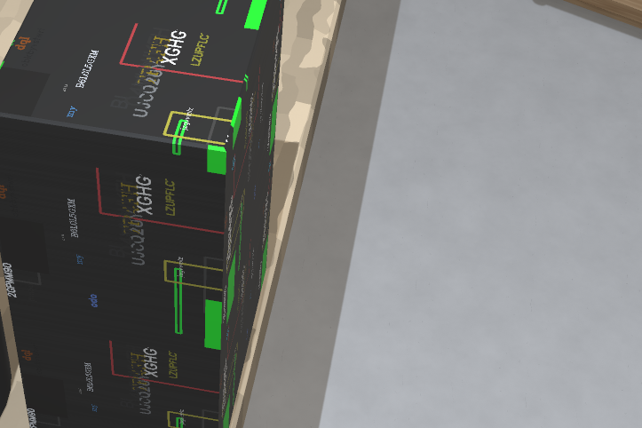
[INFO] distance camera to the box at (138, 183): 0.327 m
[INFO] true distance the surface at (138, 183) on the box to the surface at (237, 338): 0.111 m
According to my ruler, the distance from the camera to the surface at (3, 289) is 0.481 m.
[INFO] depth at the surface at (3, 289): 0.481 m
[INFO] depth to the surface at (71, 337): 0.383 m
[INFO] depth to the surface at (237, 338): 0.424 m
